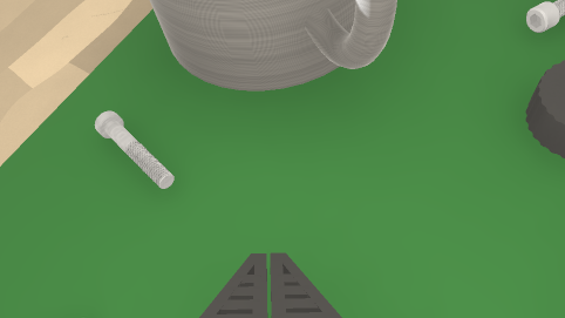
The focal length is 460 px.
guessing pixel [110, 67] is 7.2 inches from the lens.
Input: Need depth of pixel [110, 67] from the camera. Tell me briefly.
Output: 7.5 inches from the camera.
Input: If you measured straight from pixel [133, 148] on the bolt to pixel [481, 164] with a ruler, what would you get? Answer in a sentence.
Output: It's about 4.4 inches.
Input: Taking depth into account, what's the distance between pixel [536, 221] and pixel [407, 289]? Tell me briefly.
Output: Around 1.7 inches, point to point.
